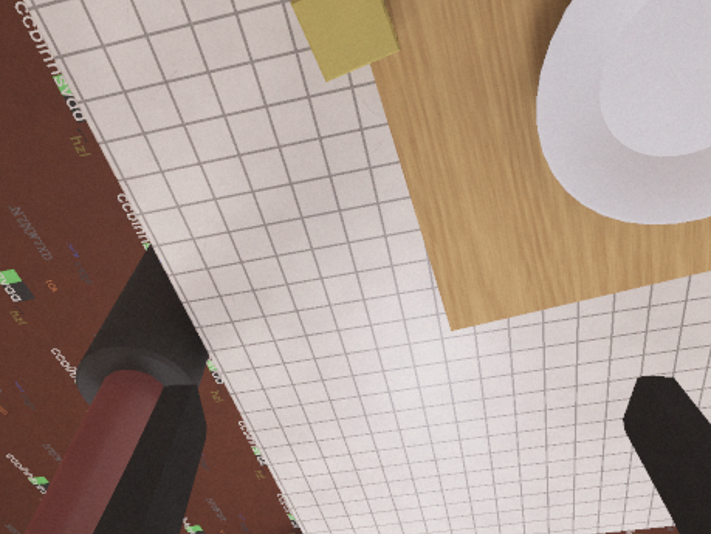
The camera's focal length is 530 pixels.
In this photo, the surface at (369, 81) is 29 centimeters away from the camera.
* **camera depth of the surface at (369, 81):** 29 centimeters
